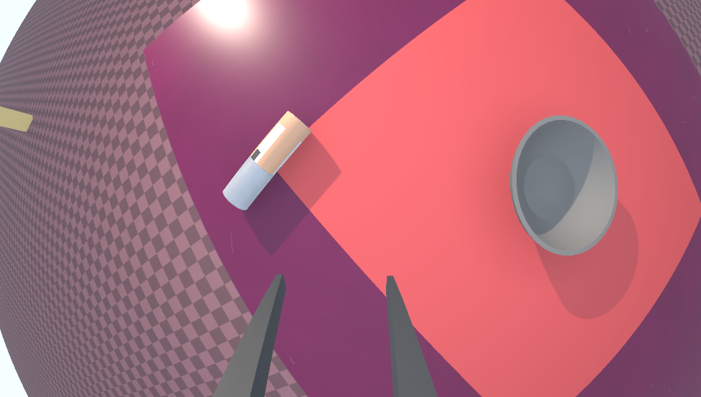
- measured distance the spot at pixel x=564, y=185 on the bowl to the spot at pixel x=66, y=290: 200.2 cm.
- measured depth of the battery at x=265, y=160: 17.8 cm.
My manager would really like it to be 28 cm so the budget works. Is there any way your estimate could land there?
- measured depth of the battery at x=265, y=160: 17.8 cm.
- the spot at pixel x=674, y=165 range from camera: 15 cm.
